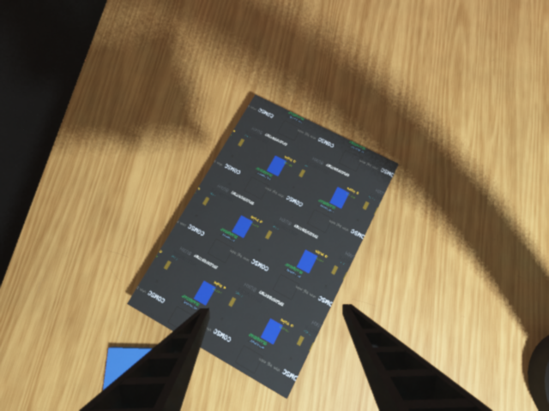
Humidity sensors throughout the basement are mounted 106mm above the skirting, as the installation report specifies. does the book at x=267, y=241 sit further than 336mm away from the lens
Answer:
No
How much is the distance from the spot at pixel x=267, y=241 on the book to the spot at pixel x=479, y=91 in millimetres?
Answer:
276mm
